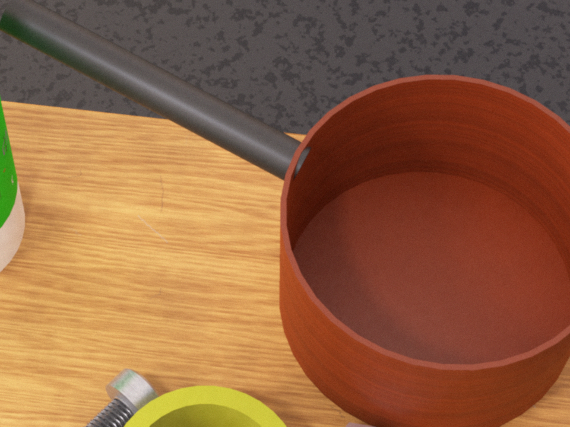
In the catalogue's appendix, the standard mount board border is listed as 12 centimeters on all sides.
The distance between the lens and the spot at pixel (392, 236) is 91.9 centimeters.
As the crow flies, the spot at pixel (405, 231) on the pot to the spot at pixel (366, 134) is 6.5 centimeters.
